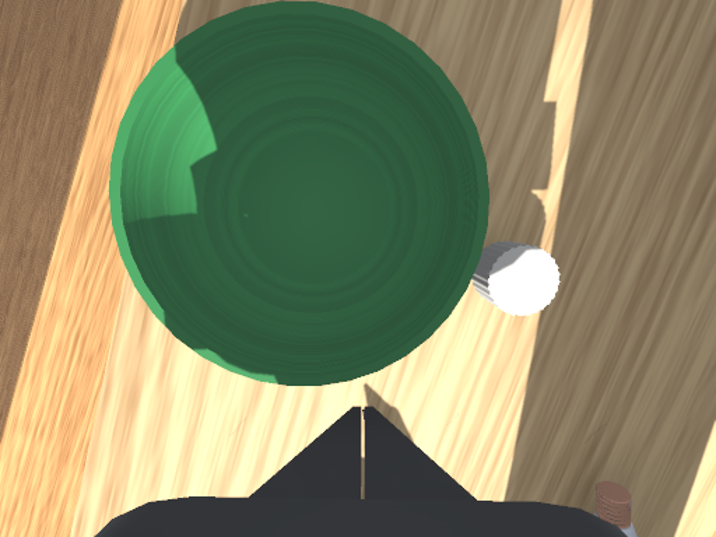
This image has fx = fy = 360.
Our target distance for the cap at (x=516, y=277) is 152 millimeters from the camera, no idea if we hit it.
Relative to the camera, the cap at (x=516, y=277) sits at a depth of 122 millimeters.
